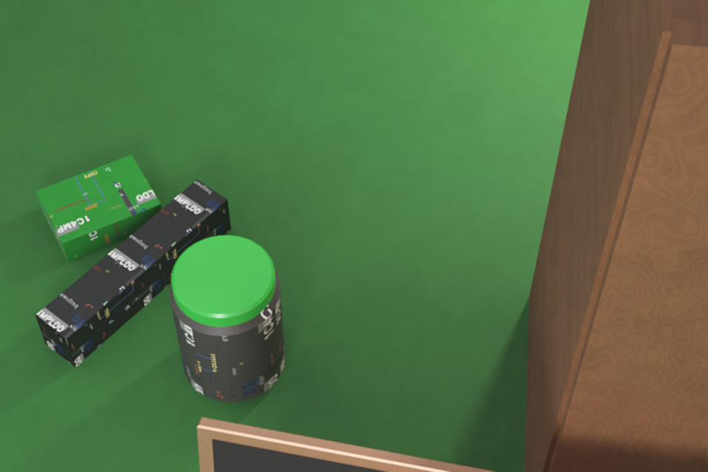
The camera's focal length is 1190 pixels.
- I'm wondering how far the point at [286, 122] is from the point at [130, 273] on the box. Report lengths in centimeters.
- 24.6 centimetres
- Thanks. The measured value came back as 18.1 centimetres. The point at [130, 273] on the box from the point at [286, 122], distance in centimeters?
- 18.1 centimetres
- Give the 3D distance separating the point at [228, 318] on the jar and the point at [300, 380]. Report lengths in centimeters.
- 9.3 centimetres
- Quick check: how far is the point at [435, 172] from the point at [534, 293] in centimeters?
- 13.5 centimetres
